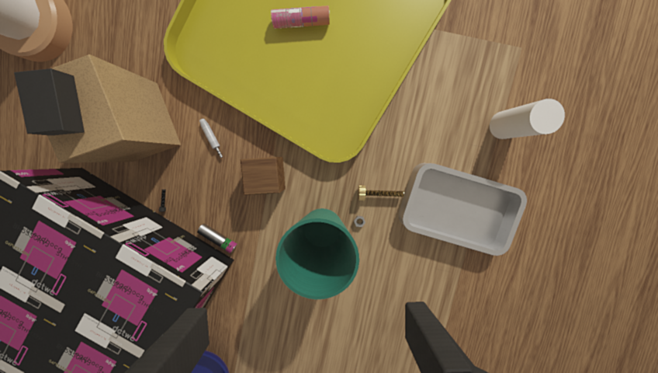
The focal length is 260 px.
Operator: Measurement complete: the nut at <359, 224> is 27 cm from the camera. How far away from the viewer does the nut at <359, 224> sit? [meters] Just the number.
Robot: 0.27
